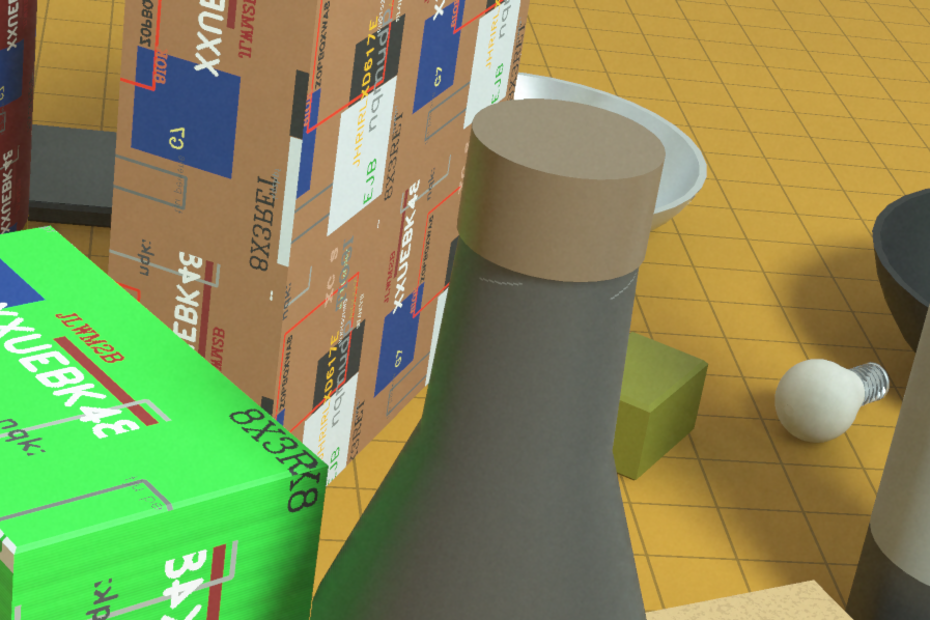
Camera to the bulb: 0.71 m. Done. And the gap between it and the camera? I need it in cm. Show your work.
Distance from the camera ≈ 71.0 cm (as stated)
Answer: 71.0 cm
